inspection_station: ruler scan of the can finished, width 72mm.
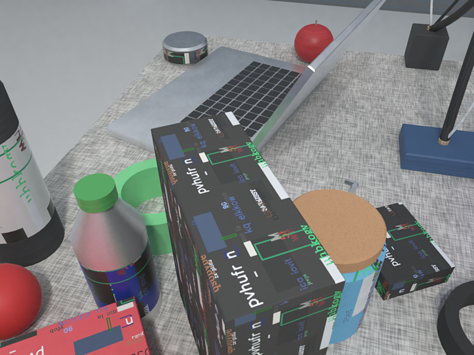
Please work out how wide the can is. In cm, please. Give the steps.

Actual size = 7.2 cm (from the question)
Answer: 7.2 cm
